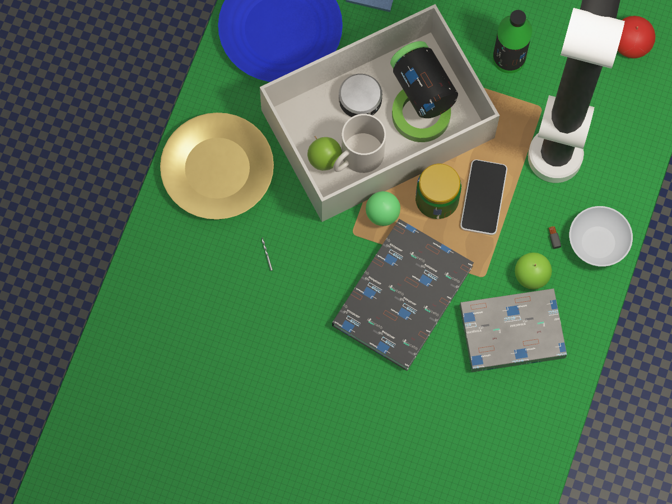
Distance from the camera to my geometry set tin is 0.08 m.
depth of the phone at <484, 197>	3.98 m.
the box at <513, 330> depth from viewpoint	3.88 m.
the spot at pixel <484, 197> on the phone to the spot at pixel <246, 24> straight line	0.59 m.
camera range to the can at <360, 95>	4.01 m.
